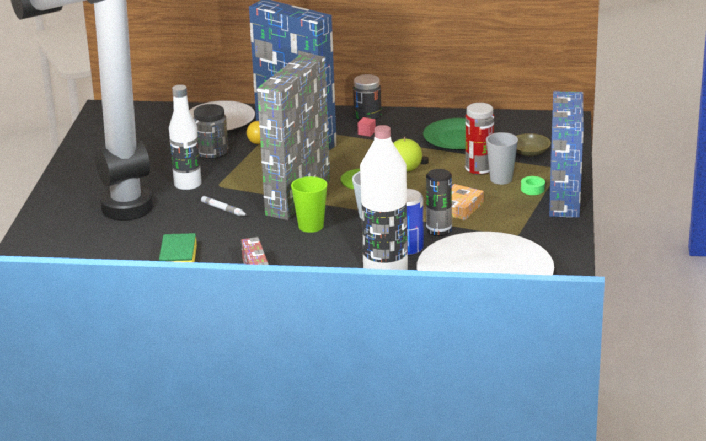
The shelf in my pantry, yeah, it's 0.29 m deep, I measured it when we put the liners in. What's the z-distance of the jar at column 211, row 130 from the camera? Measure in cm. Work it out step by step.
Actual size ≈ 12.2 cm
Edge pixels: (207, 104), (216, 157)
Size in pixels = sqrt((216 - 207)^2 + (157 - 104)^2) = 54 px
Focal length ≈ 1630 px
Depth = focal length * actual size / size in pixels = 1630 * 12.2 / 54 = 368.3 cm
